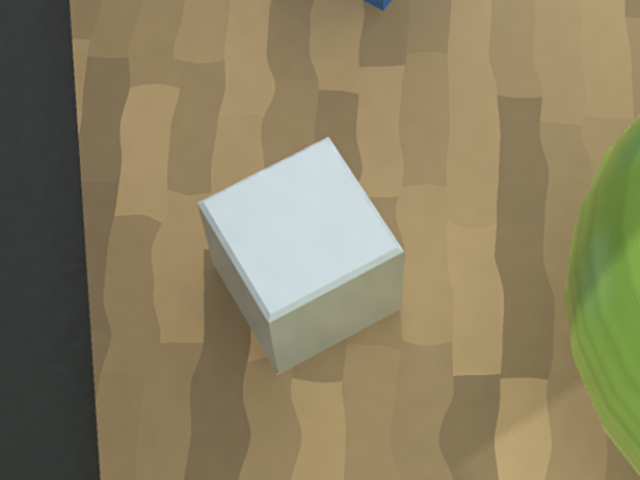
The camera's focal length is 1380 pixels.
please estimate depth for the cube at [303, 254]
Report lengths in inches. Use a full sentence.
The range from the camera to the cube at [303, 254] is 9.1 inches.
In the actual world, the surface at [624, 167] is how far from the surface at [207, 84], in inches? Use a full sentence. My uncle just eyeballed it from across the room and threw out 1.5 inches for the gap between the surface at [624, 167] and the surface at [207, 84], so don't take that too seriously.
From the surface at [624, 167] to the surface at [207, 84] it is 4.1 inches.
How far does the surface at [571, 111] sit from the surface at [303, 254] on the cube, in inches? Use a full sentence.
The distance from the surface at [303, 254] on the cube to the surface at [571, 111] is 2.8 inches.
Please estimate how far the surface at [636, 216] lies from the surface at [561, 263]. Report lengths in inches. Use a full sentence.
The distance from the surface at [636, 216] to the surface at [561, 263] is 2.5 inches.
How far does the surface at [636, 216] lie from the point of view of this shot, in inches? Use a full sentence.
Seen from the camera, the surface at [636, 216] lies at a depth of 7.6 inches.
